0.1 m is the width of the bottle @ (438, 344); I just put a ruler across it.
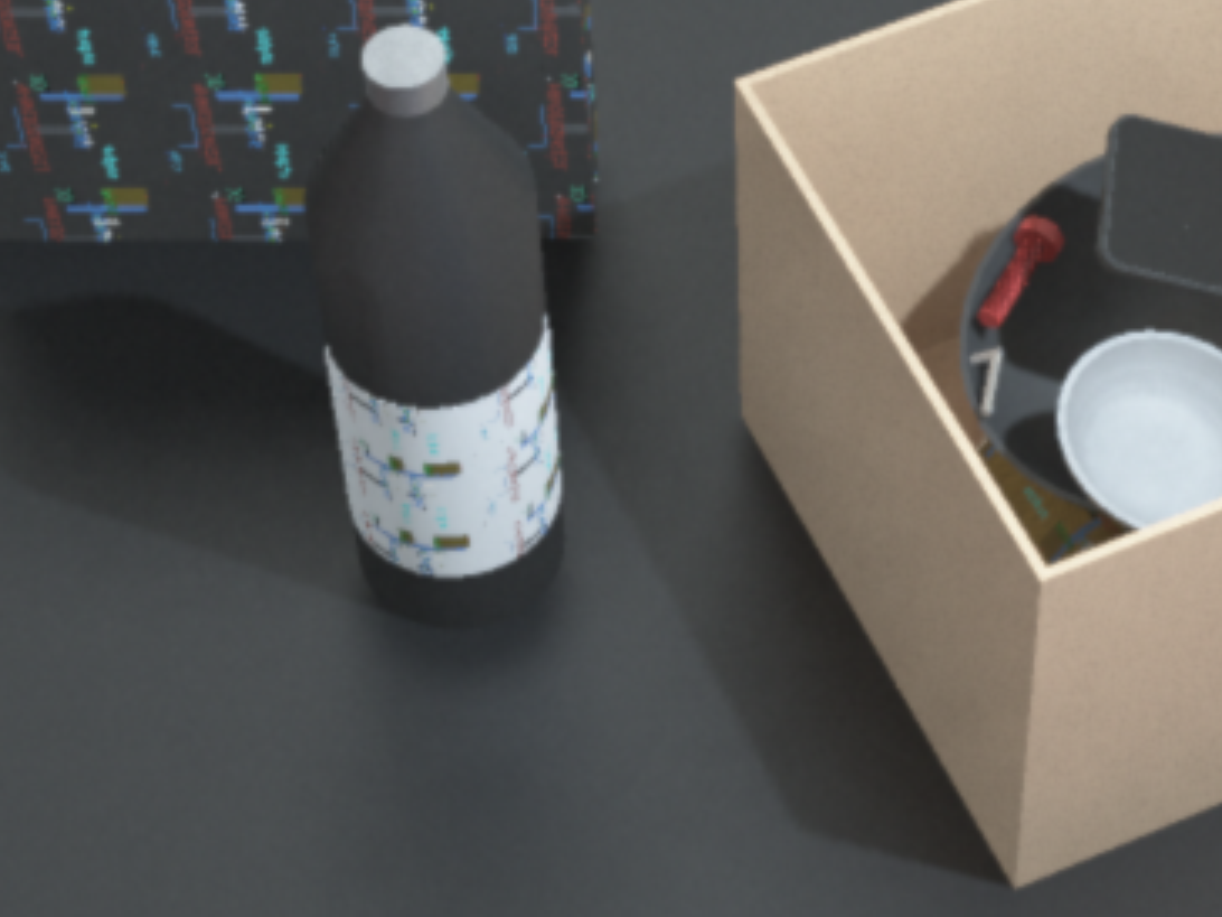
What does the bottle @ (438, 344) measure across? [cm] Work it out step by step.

Real size ≈ 10.0 cm (as stated)
There's nothing to calculate: the width is 10.0 cm.
